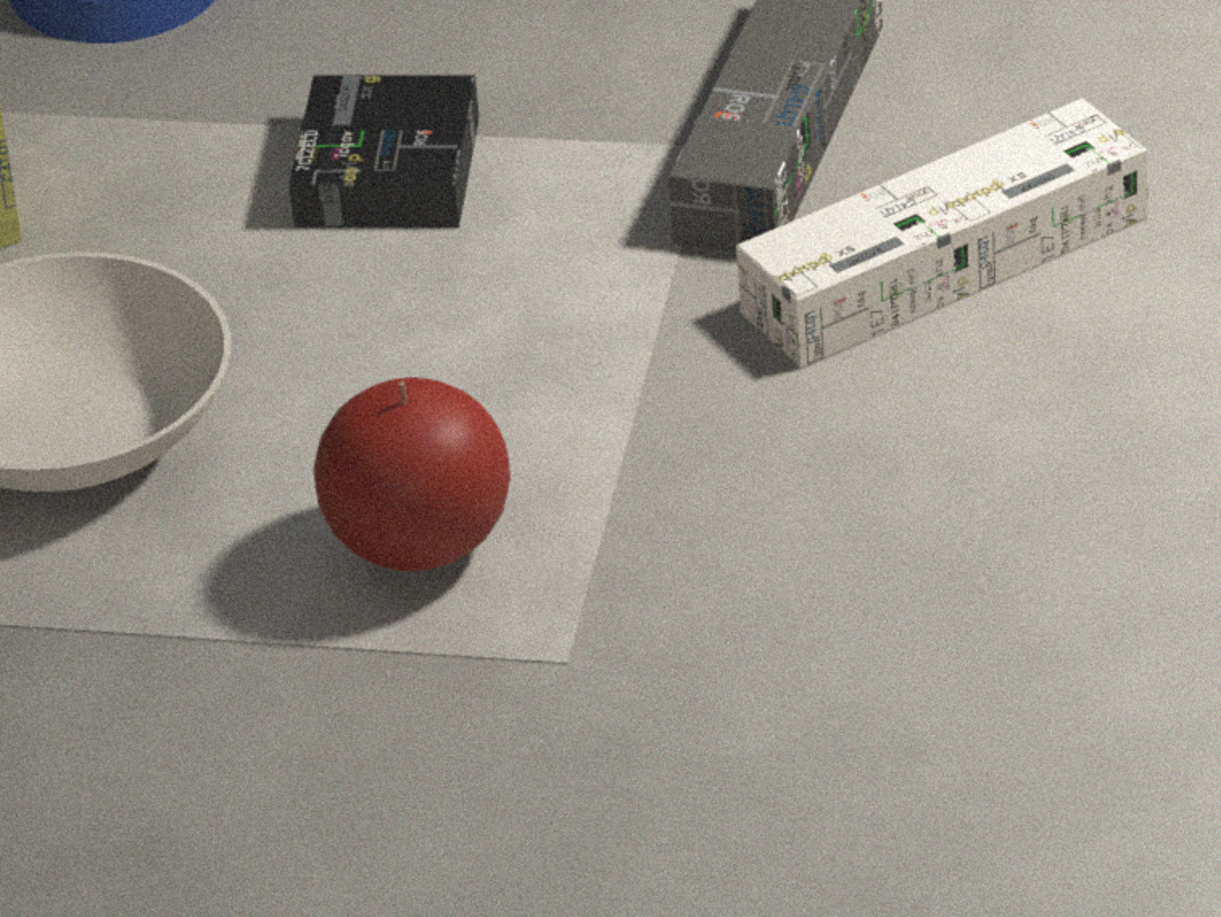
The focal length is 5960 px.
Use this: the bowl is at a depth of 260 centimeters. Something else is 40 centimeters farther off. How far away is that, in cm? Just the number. 300
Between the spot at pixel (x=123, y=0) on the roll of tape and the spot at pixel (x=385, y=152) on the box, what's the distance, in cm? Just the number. 19
